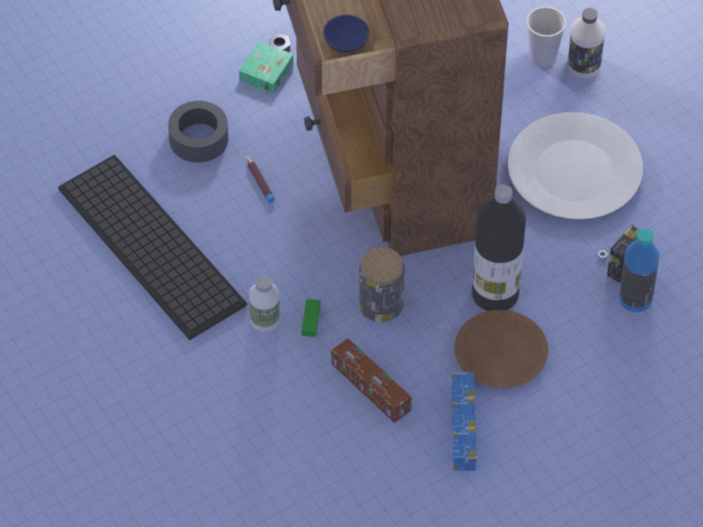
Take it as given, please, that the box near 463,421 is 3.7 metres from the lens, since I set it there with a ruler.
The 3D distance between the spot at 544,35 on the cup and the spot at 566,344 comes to 0.49 metres.
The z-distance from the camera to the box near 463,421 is 3.7 metres.
